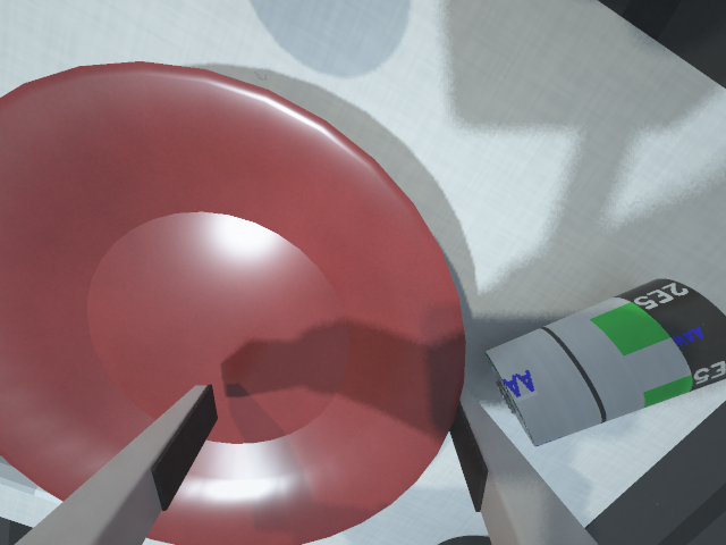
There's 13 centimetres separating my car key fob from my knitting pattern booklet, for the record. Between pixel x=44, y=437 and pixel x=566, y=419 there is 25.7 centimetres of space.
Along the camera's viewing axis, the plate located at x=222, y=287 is 15.8 centimetres out.
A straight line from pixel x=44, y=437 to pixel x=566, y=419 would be 25.7 centimetres long.
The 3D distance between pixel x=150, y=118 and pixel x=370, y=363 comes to 14 centimetres.
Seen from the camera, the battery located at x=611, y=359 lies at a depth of 12.7 centimetres.
